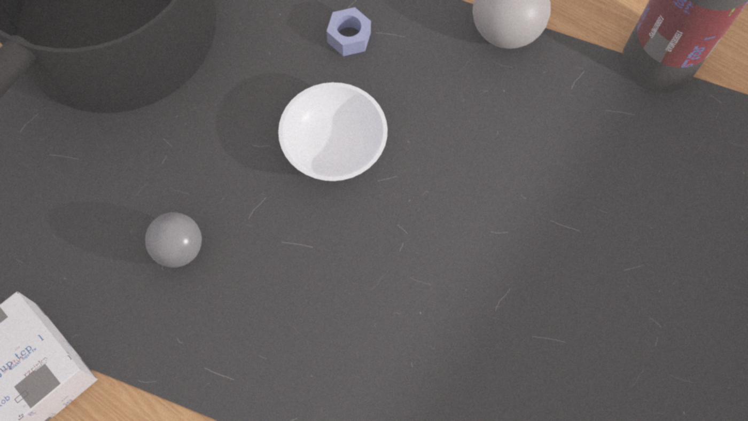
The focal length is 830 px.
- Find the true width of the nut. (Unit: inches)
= 1.4
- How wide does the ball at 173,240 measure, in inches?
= 1.5
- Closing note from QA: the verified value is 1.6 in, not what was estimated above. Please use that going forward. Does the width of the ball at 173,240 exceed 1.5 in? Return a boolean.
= True
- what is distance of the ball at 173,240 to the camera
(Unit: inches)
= 24.3
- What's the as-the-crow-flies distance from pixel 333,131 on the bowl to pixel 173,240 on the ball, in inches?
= 6.4
